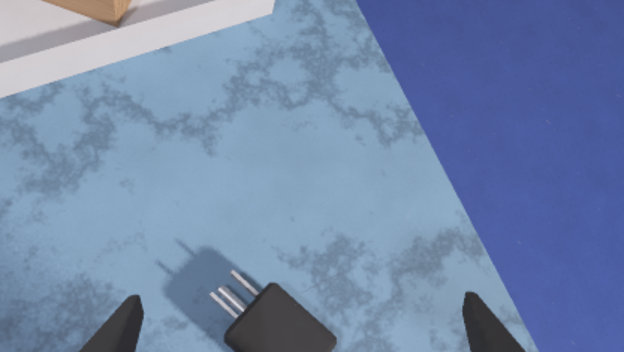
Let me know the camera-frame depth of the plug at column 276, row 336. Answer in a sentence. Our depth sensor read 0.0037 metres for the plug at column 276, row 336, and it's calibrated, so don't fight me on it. About 0.244 metres, going by the photo. Is 0.0037 metres a typo?
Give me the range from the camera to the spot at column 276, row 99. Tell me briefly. Roughly 0.314 metres from the viewpoint.
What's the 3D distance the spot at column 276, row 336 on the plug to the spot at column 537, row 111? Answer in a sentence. My estimate is 1.052 metres.
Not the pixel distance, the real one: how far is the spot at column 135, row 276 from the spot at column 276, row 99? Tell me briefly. Around 0.113 metres.
